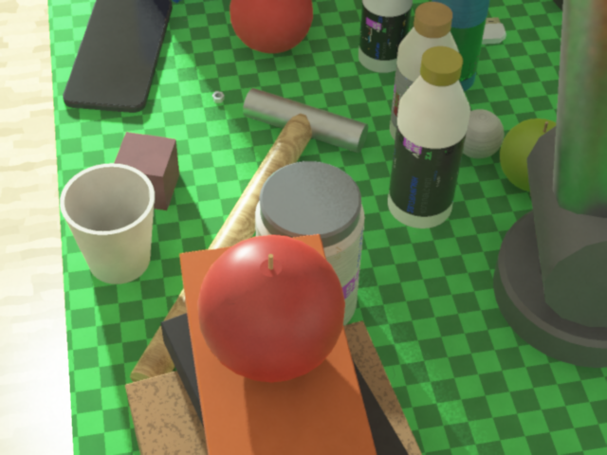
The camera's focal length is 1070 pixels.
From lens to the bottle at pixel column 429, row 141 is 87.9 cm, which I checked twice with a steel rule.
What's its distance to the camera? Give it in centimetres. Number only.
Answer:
87.9
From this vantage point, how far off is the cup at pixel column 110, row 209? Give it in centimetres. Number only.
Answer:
92.8
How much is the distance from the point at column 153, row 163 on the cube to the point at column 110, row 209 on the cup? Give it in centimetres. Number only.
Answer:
5.7
